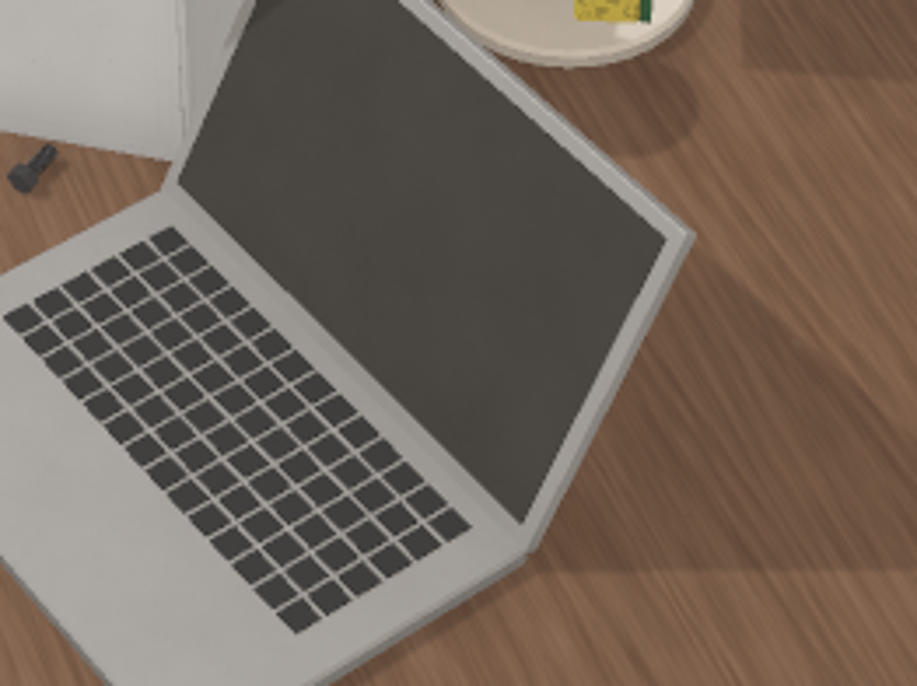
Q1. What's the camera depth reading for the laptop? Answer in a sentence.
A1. I'd estimate 1.93 m.

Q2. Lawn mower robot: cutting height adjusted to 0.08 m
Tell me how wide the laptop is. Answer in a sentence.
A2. I'd put it at 0.36 m.

